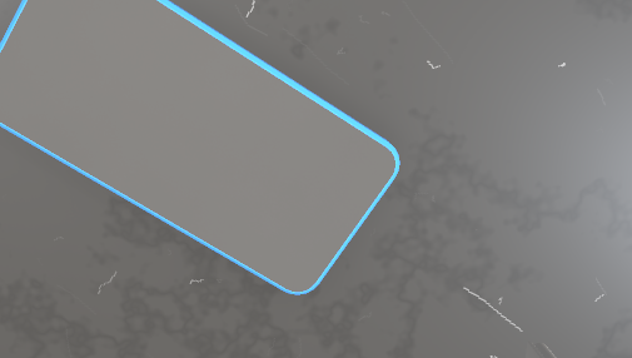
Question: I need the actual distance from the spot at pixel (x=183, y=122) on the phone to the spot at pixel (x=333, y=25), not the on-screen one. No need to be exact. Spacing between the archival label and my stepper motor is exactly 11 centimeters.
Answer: 7 centimeters

